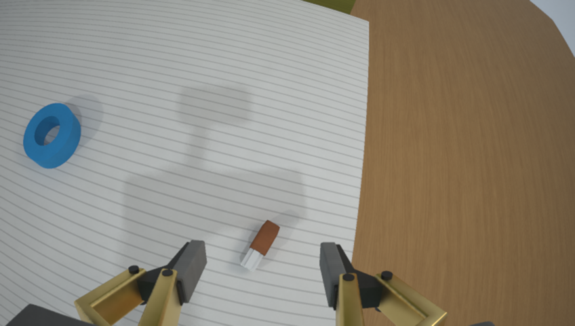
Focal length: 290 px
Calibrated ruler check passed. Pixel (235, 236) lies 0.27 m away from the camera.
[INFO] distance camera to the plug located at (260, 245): 0.25 m
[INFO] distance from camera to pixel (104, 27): 0.34 m
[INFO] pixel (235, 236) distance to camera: 0.27 m
